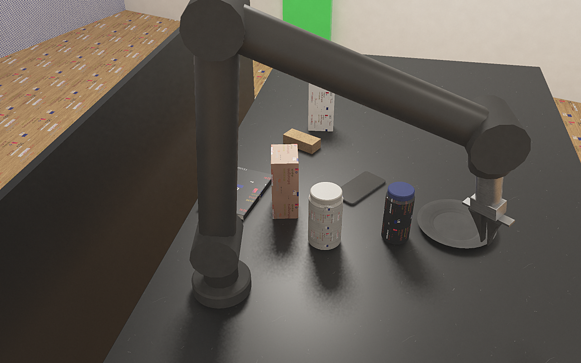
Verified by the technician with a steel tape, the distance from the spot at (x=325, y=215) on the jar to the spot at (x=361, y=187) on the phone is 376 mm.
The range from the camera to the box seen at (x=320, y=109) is 2201 mm.
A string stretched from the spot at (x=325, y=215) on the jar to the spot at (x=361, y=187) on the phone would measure 376 mm.
